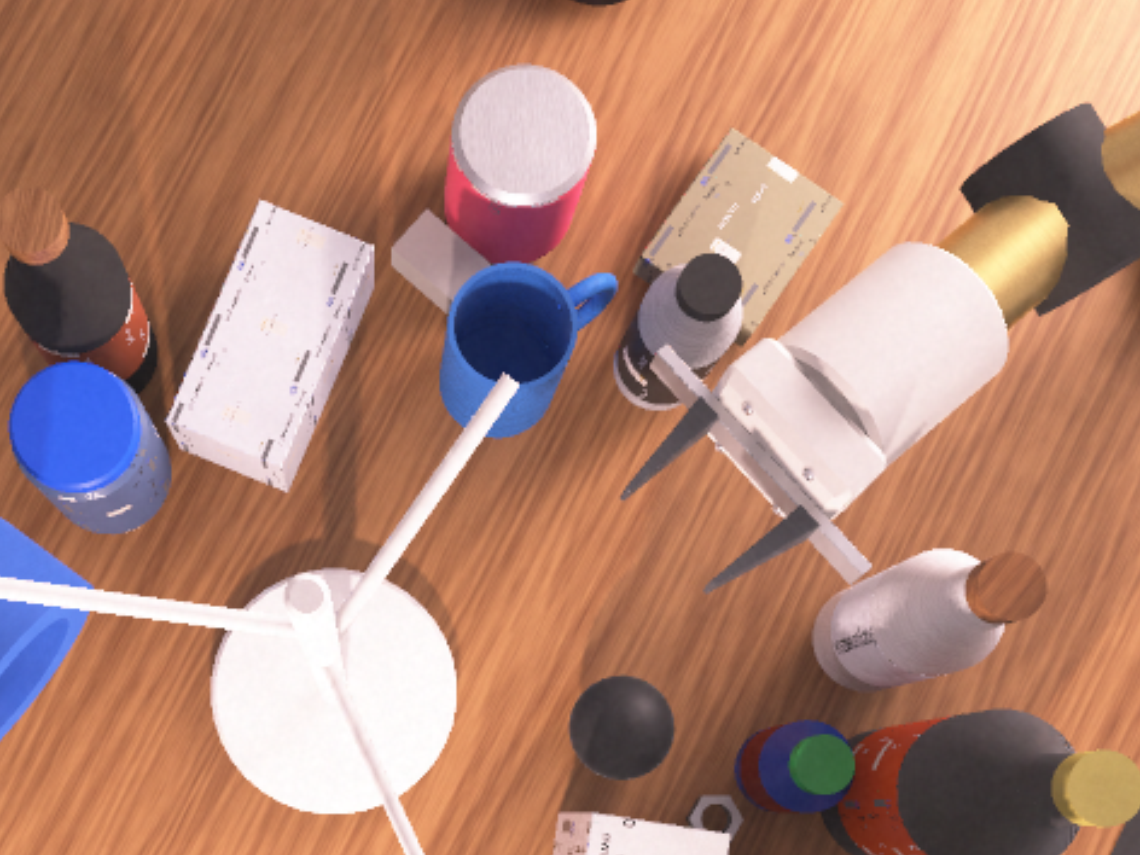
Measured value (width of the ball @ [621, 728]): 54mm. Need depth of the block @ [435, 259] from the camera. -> 982mm
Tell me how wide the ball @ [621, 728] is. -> 54mm
